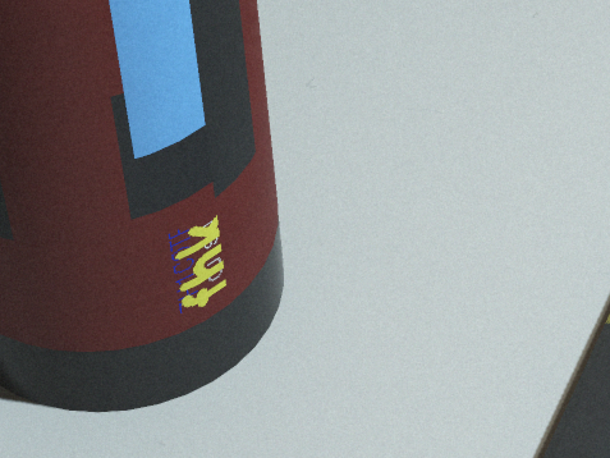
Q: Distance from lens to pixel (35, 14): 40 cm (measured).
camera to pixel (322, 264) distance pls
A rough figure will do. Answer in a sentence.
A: Relative to the camera, pixel (322, 264) sits at a depth of 50 cm.
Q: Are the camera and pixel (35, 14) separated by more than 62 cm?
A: Nope
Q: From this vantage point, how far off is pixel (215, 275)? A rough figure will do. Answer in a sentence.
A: The depth at pixel (215, 275) is 46 cm.
